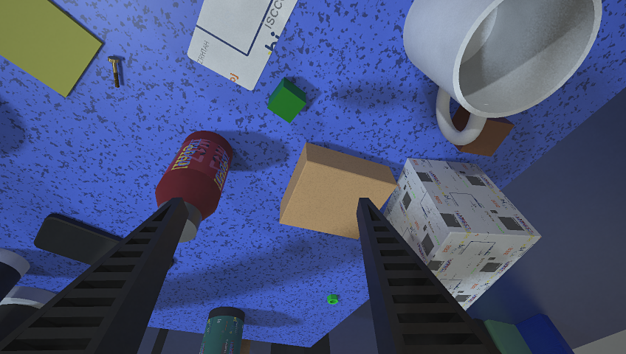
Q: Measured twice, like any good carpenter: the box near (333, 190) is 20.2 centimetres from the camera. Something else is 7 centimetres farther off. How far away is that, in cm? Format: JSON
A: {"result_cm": 27.2}
